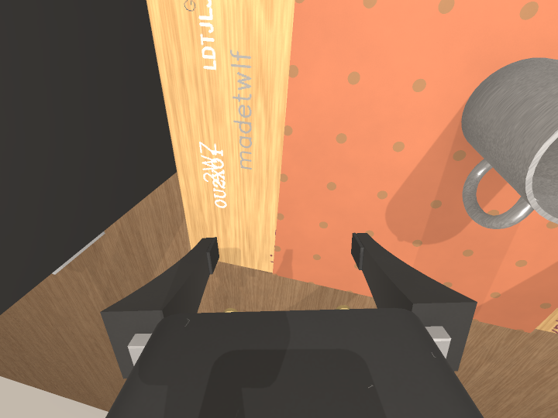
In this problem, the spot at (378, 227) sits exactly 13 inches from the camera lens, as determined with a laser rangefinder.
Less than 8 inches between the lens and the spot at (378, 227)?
no
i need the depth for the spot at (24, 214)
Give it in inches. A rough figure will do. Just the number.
14
